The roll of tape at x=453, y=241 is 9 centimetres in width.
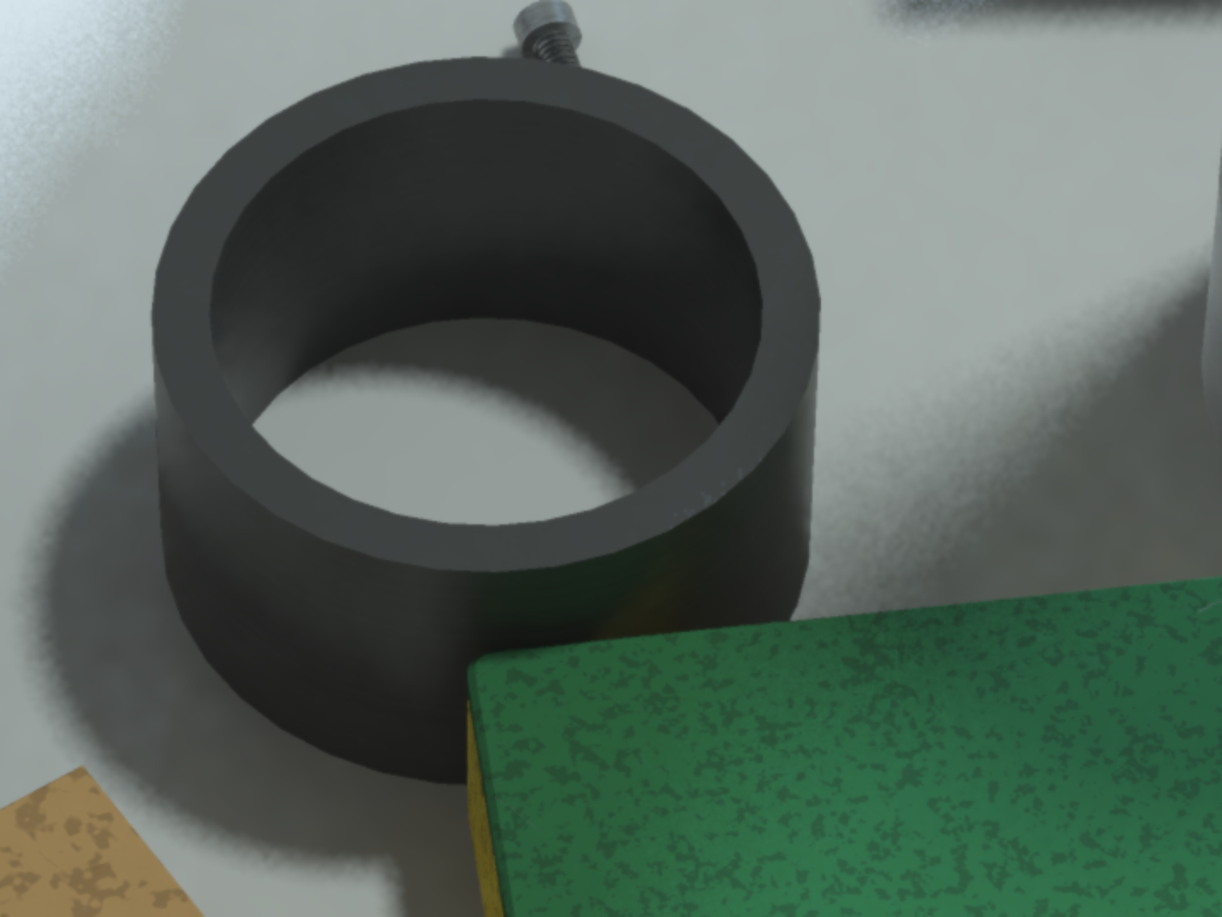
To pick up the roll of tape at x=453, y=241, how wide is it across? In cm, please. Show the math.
Real size ≈ 9.0 cm, as given
So the width is 9.0 cm.
